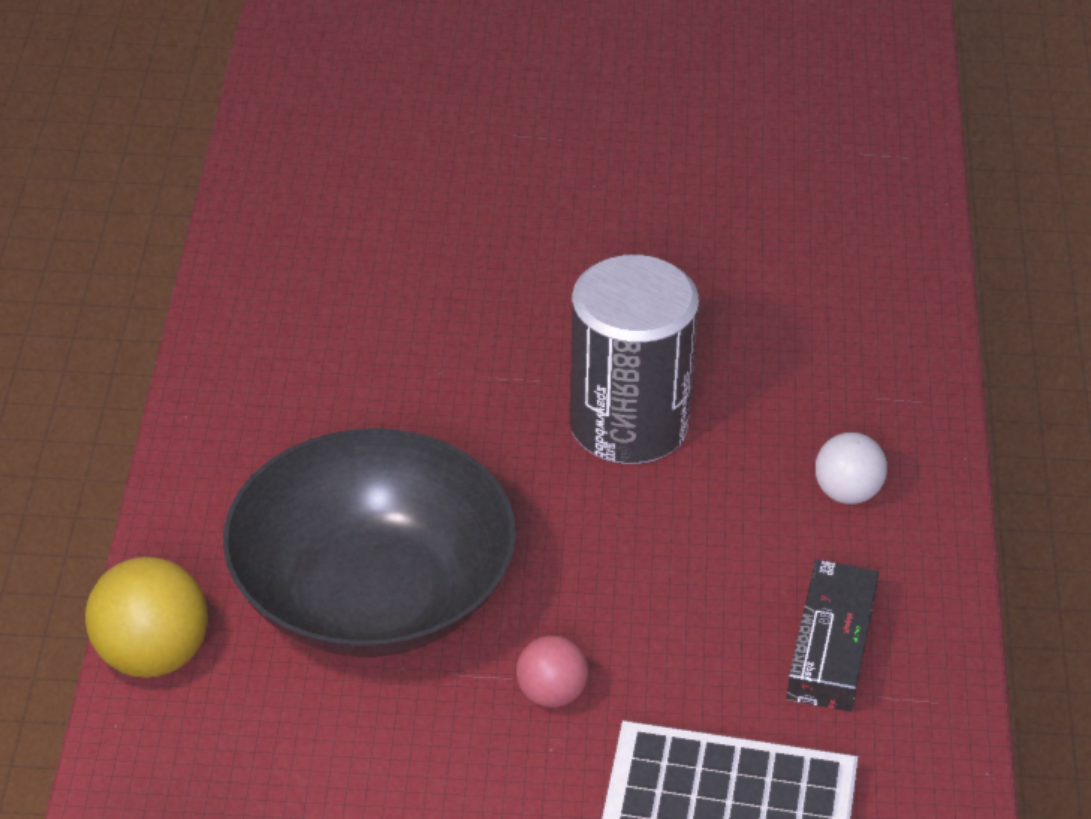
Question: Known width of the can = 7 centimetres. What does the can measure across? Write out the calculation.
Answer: True size ≈ 7.0 cm, as given
No estimate is needed, so the answer is 7.0 cm.
